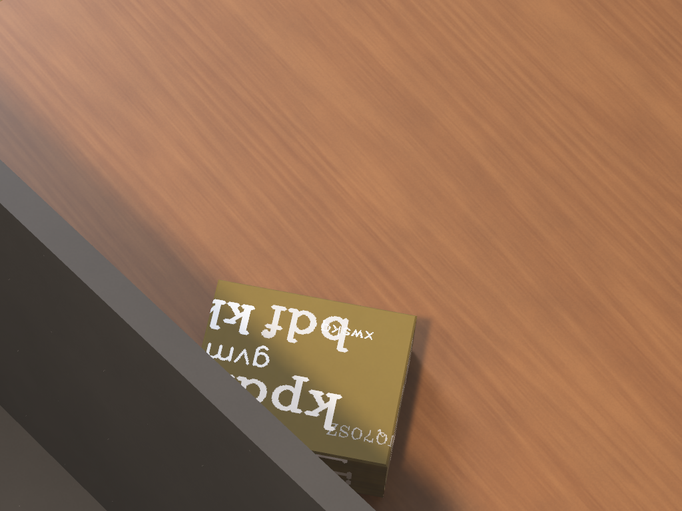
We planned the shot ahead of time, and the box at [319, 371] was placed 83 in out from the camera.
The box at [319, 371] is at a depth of 83 in.
